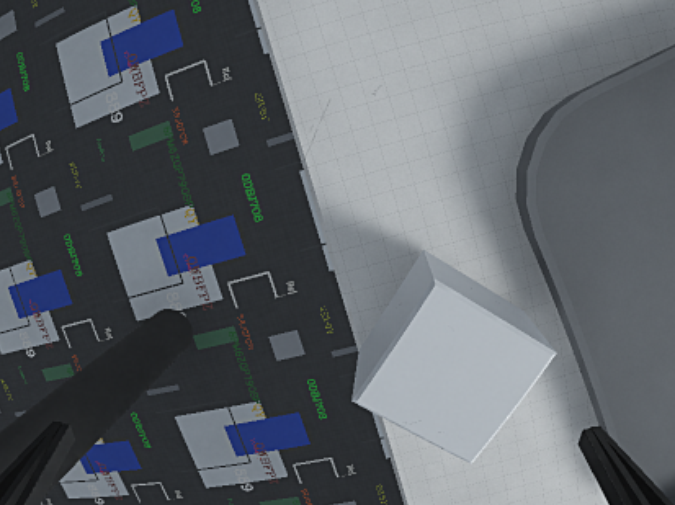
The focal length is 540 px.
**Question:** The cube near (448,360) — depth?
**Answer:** 16 cm.

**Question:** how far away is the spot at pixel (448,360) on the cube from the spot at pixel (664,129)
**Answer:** 12.7 cm.

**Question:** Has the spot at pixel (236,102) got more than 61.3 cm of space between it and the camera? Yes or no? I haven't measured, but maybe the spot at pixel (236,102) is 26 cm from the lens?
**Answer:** Yes.

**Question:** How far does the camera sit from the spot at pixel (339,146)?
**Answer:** 19.7 cm.

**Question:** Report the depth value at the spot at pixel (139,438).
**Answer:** 104.1 cm.

